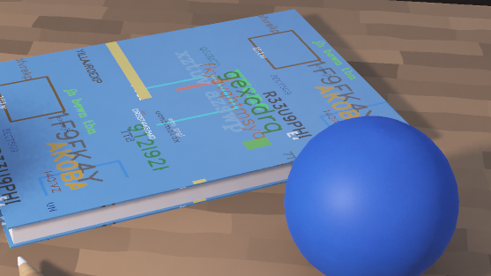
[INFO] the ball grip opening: 0.069 meters
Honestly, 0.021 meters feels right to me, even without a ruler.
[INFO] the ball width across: 0.069 meters
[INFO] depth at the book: 0.507 meters
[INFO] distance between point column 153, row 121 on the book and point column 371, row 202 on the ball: 0.157 meters
